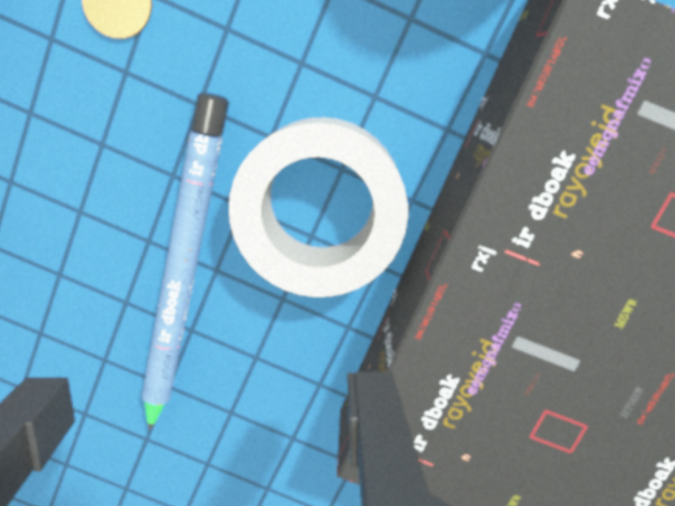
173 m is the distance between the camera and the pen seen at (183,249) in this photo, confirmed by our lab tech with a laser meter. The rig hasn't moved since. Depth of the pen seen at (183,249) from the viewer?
I think there's been a mix-up: it looks like 173 mm, not 173 m.
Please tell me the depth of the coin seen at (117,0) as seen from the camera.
Roughly 157 mm.
